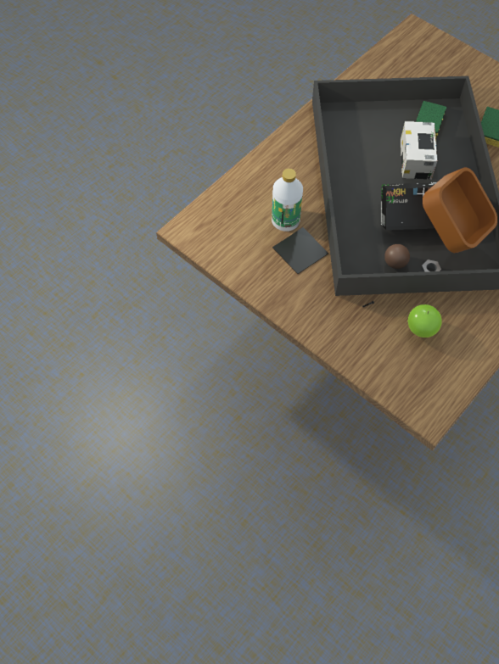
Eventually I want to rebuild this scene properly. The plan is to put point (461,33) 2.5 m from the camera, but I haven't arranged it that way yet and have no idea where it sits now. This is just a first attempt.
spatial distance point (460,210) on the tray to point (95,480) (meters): 1.23
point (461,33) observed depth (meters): 3.19
